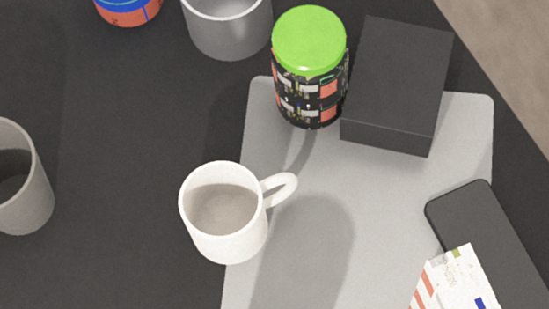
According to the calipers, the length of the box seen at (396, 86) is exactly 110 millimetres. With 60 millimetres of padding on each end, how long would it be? 230 millimetres
